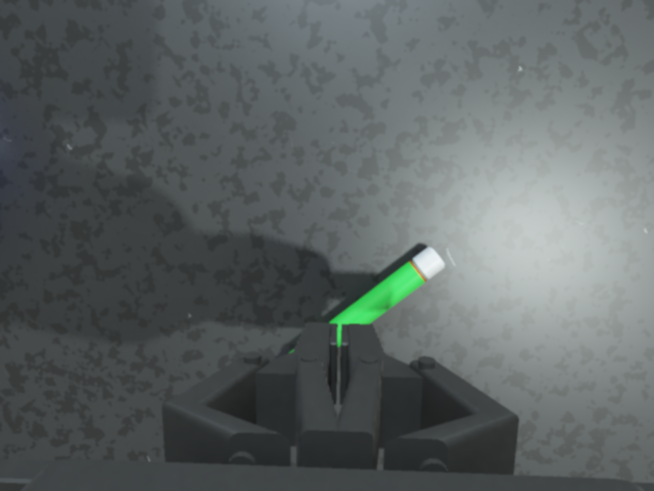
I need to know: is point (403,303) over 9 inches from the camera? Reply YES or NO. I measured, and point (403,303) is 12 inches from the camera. YES
